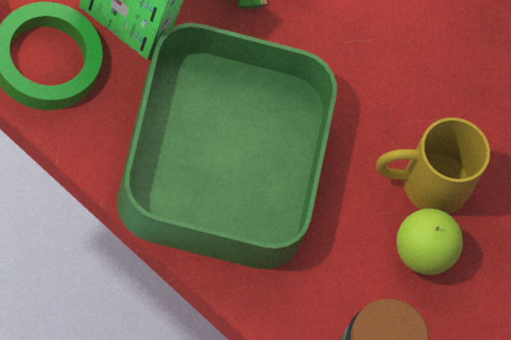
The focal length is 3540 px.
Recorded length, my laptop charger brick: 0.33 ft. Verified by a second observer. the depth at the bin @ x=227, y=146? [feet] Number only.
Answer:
11.4
